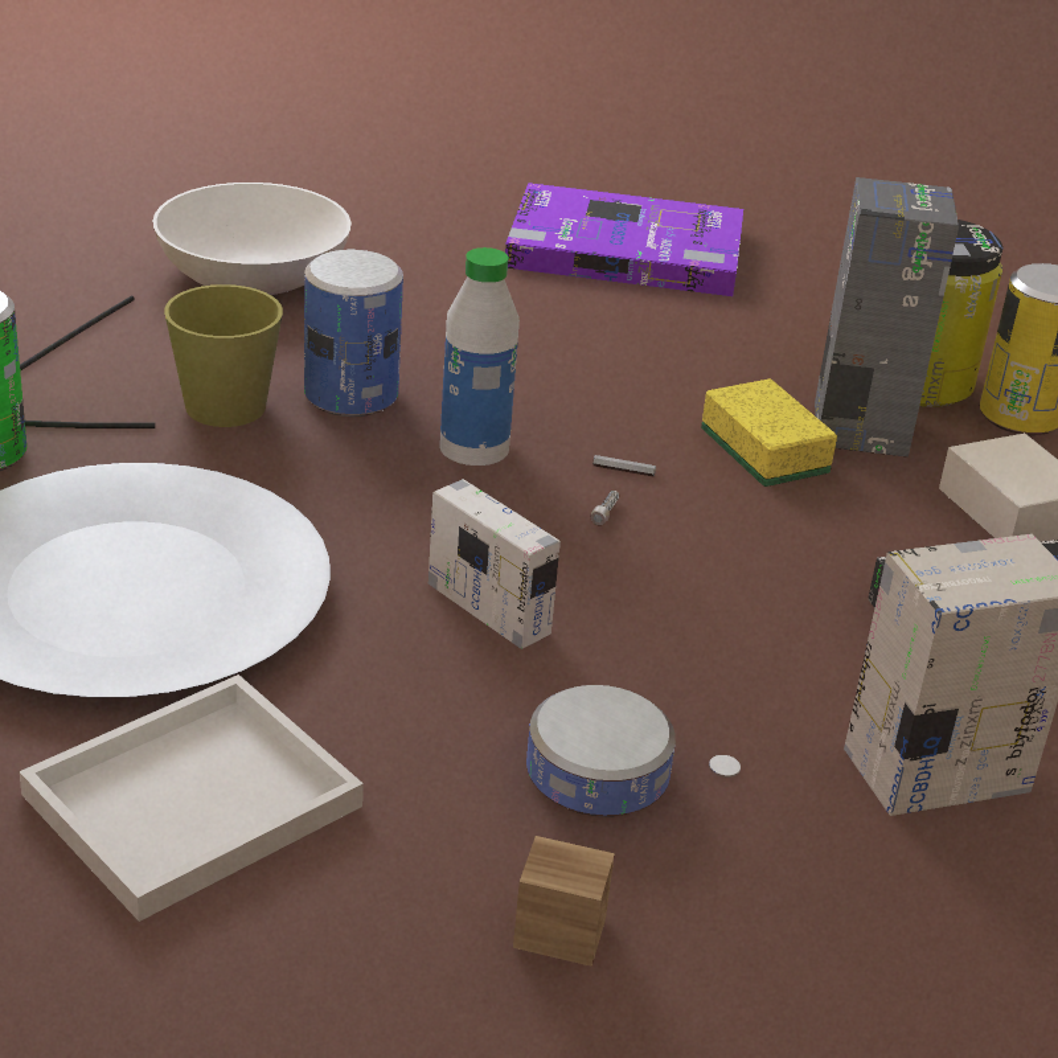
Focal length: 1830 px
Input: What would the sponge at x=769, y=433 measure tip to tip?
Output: Around 10.2 centimetres.
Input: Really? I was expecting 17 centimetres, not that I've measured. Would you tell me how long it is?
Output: Around 10.2 centimetres.
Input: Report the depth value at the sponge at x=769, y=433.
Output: Around 136 centimetres.
